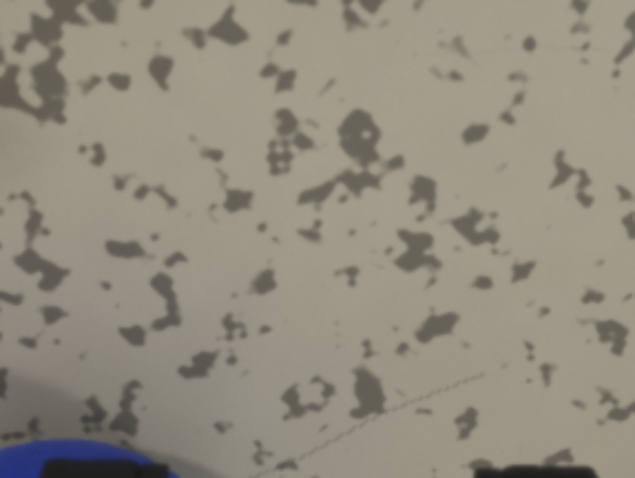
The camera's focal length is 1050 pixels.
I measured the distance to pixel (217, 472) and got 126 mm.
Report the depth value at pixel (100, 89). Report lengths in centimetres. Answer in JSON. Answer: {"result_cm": 10.1}
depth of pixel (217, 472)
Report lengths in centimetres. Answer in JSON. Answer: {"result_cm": 12.6}
